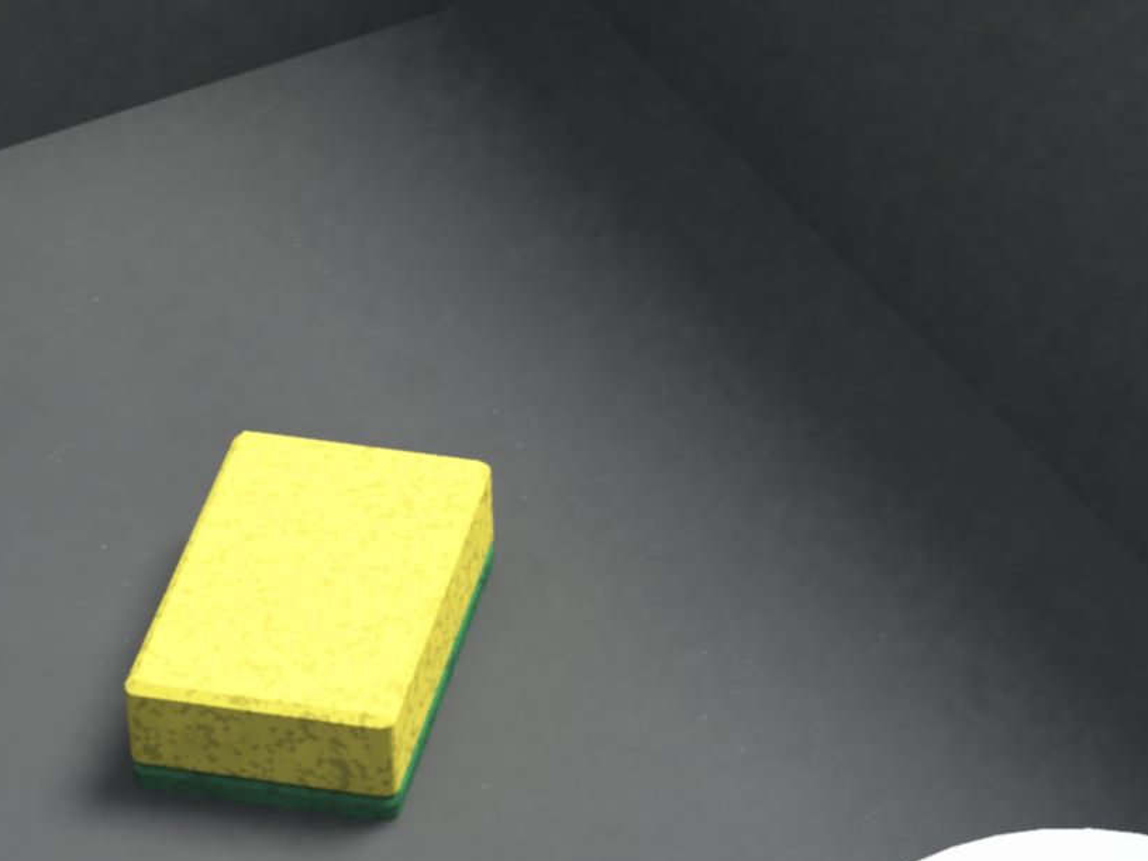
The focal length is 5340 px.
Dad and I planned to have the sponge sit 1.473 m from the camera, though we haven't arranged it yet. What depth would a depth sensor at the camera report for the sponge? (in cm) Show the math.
Actual size ~ 6.1 cm
Endpoints: (175, 574), (451, 677)
Size in the image = sqrt((451 - 175)**2 + (677 - 574)**2) = 295 px
Depth = focal length * actual size / size in the image = 5340 * 6.1 / 295 = 110.4 cm
